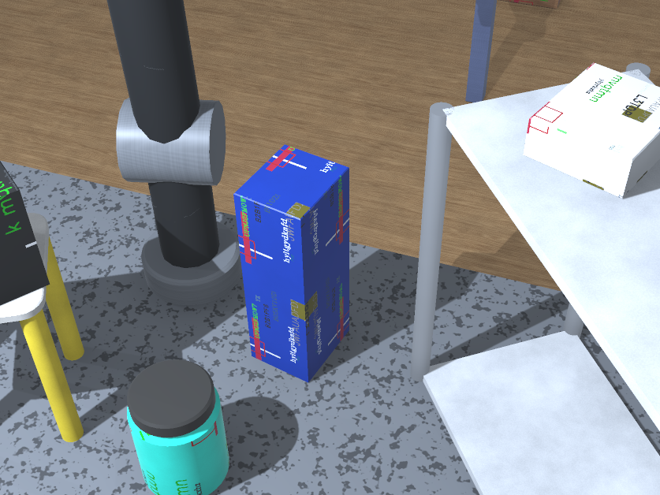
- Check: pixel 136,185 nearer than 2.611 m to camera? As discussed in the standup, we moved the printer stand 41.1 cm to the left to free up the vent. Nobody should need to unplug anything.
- yes
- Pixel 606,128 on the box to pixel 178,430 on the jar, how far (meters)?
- 0.367 m
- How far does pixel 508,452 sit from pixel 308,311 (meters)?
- 0.204 m
